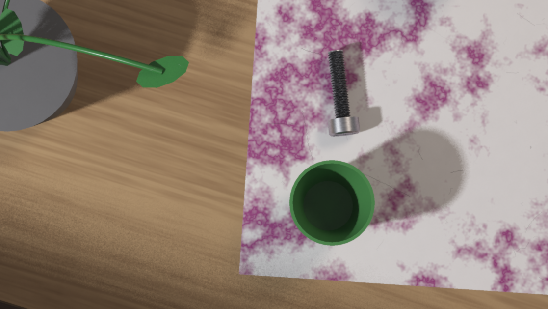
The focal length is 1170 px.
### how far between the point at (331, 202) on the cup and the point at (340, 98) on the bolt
101 mm

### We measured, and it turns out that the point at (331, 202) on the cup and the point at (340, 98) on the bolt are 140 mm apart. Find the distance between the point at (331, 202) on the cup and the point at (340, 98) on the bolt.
140 mm

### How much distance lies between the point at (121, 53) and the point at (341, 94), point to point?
305 mm

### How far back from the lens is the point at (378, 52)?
1604 mm

